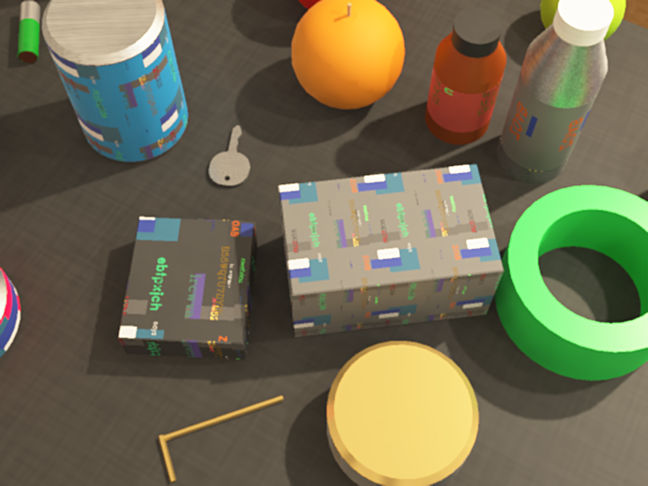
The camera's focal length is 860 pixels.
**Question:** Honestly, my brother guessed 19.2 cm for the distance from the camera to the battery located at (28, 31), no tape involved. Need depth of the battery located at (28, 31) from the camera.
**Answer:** 63.7 cm

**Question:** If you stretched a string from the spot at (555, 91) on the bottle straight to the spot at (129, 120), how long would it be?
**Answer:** 26.6 cm

